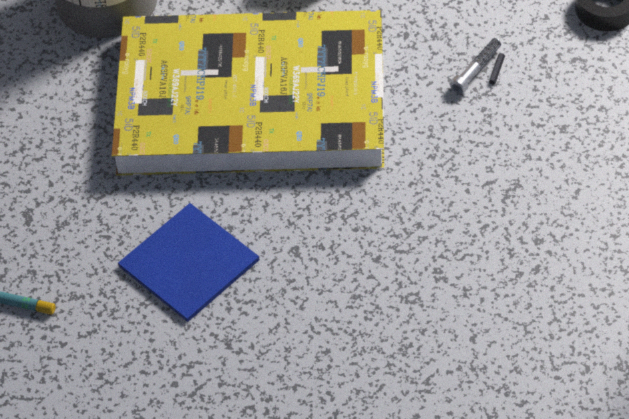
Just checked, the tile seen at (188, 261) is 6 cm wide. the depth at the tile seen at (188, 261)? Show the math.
Real size ≈ 6.0 cm (given)
Endpoints: (151, 293), (224, 230)
Size in the image = √((224 − 151)² + (293 − 230)²) = 96 px
Focal length ≈ 2140 px
Distance from the camera = focal length × real size / size in the image = 2140 × 6.0 / 96 = 133.8 cm
